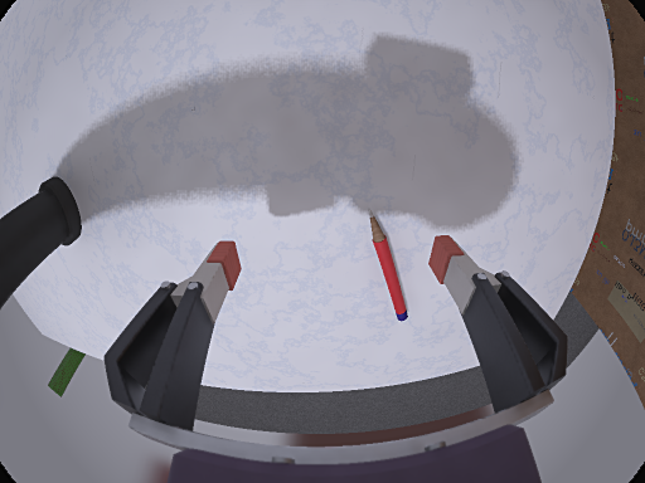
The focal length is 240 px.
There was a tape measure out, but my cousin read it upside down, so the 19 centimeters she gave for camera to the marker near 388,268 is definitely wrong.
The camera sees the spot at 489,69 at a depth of 11.4 centimeters.
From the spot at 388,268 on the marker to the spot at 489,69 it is 17.8 centimeters.
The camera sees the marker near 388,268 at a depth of 19.2 centimeters.
